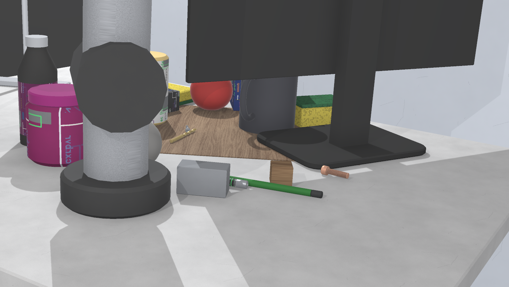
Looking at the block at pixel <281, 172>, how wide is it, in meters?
Somewhere near 0.029 metres.
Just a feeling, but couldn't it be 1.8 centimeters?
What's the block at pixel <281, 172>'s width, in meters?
It measures about 0.029 metres.
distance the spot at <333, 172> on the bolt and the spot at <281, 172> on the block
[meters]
That's roughly 0.088 metres.
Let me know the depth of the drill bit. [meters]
Depth: 1.073 metres.
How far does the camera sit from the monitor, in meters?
1.018 metres, roughly.
